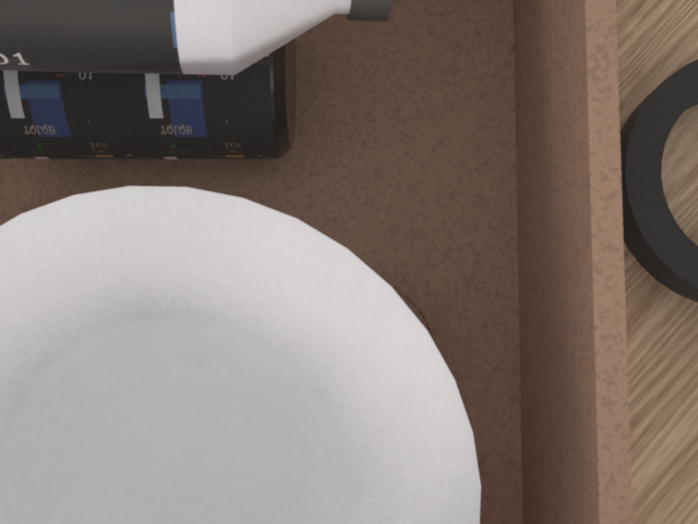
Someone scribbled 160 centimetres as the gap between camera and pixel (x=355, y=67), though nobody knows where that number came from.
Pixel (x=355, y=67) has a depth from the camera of 38.1 centimetres.
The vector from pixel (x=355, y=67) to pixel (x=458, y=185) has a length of 6.8 centimetres.
